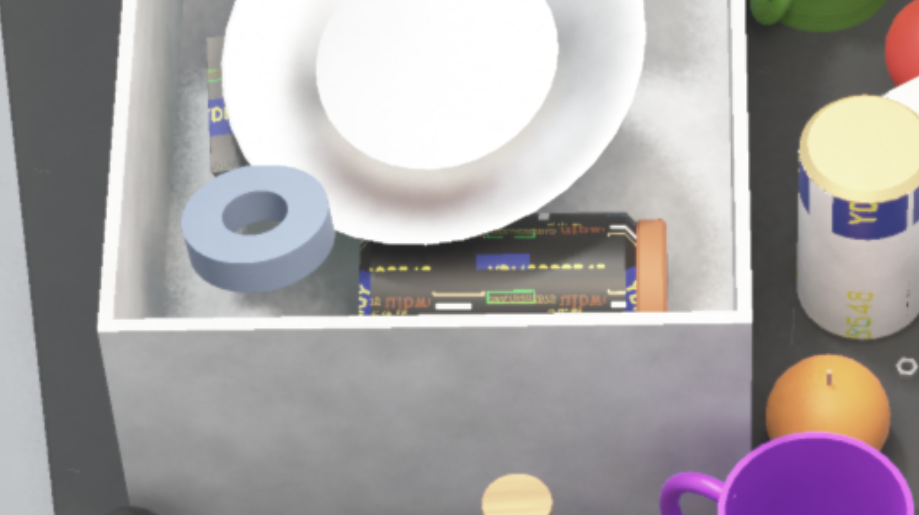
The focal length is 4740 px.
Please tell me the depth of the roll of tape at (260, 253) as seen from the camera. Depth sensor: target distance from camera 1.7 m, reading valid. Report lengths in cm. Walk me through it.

Depth = 170.0 cm (your figure)
Answer: 170.0 cm
